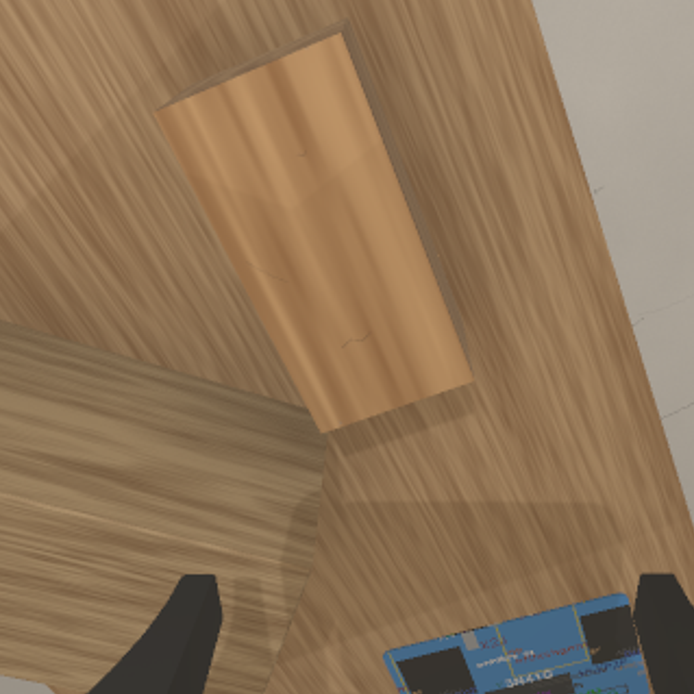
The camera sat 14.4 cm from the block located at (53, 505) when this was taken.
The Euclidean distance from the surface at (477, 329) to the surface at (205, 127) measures 7.9 cm.
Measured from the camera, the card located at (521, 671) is 23.8 cm away.
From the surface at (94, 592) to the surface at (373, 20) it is 12.3 cm.
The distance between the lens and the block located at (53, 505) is 14.4 cm.
